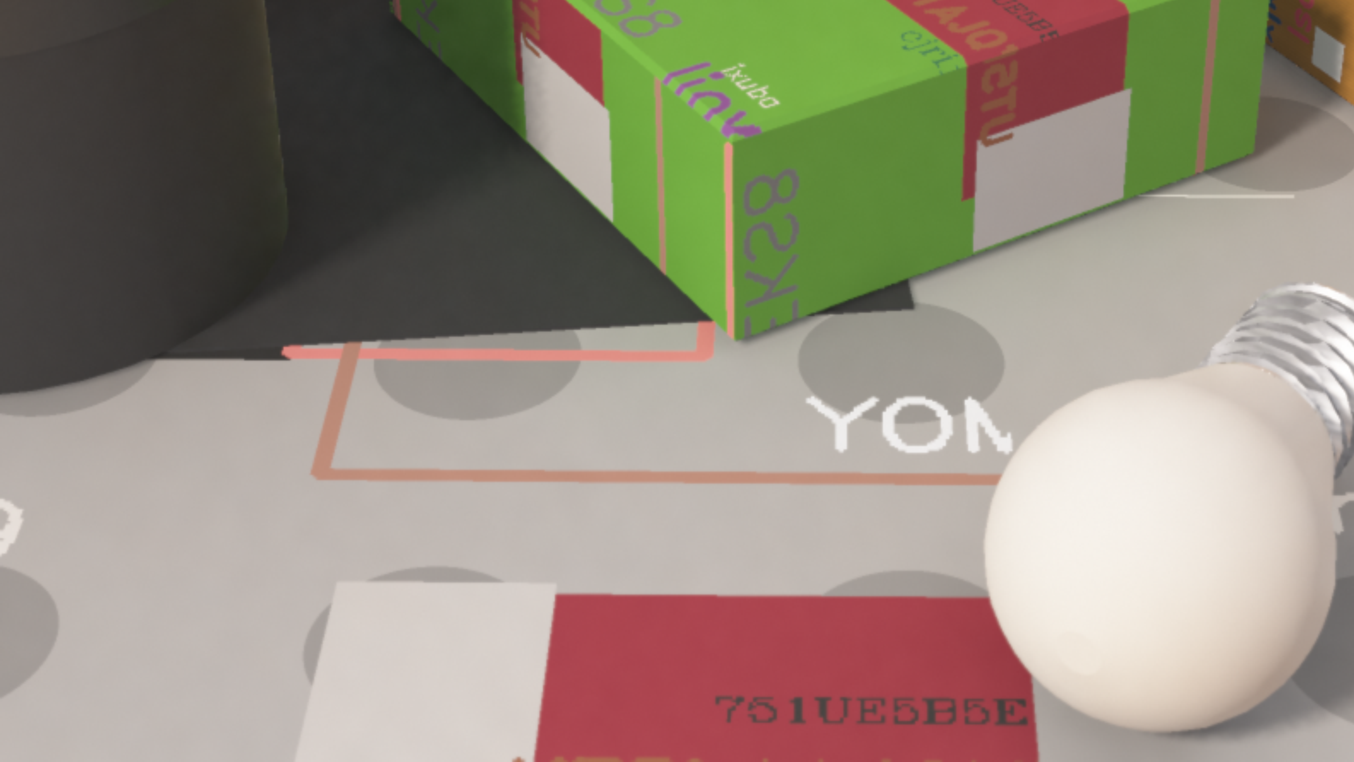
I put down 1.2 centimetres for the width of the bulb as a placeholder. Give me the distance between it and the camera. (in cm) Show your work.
True size ≈ 2.8 cm
Edges: (1023, 444), (1333, 540)
Apparent size = √((1333 − 1023)² + (540 − 444)²) = 325 px
Focal length ≈ 2750 px
Distance = focal length × true size ÷ apparent size = 2750 × 2.8 ÷ 325 = 23.7 cm
